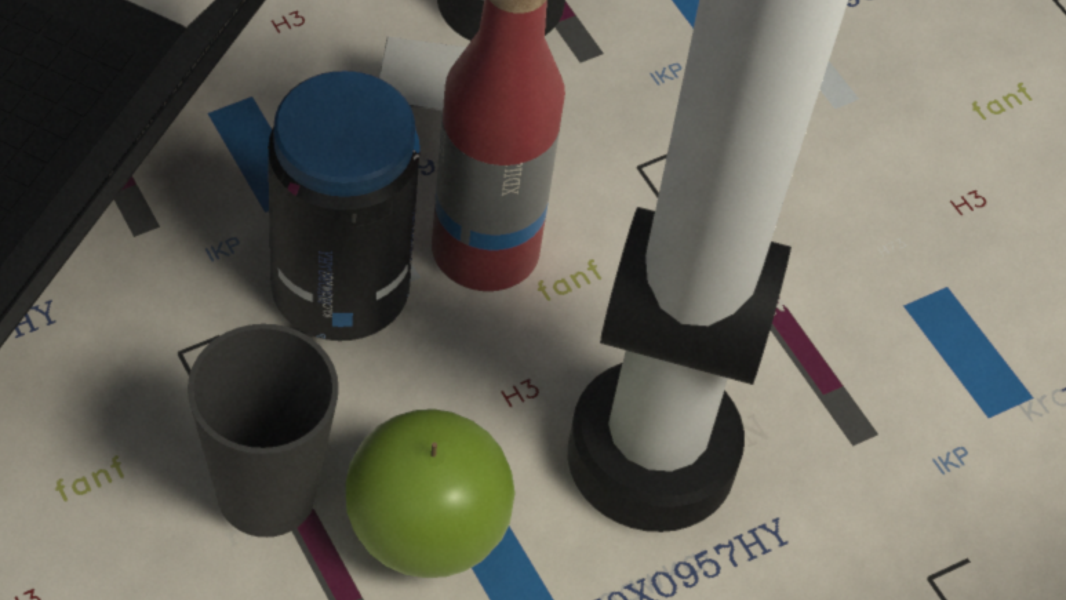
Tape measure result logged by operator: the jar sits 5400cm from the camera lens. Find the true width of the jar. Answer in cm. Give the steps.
5400cm can't be right, so I'll go by the picture.
Distance ≈ 111.3 cm
Opposite edges: (269, 205), (415, 205)
Span in pixels = 415 − 269 = 146 px
Focal length ≈ 2230 px
Real span = distance × span in pixels / focal length = 111.3 × 146 / 2230 = 7.3 cm
